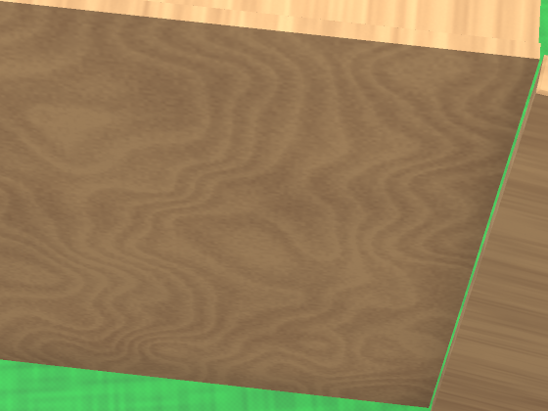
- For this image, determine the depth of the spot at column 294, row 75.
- About 550 millimeters
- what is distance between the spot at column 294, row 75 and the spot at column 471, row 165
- About 77 millimeters
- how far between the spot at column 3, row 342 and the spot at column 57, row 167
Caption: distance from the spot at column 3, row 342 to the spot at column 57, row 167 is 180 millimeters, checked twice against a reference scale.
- 180 millimeters
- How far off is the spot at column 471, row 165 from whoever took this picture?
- About 589 millimeters
